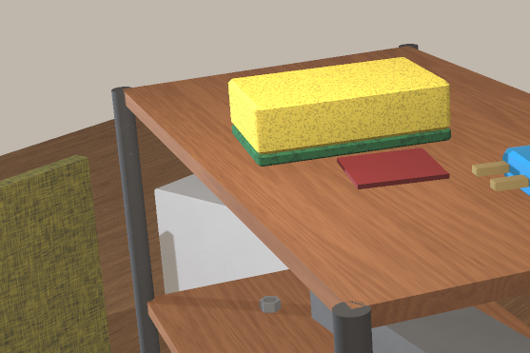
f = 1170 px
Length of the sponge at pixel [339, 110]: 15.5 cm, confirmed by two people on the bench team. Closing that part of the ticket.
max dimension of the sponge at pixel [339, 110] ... 15.5 cm.
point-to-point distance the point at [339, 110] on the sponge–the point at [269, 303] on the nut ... 30.3 cm.
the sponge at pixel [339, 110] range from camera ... 79.6 cm.
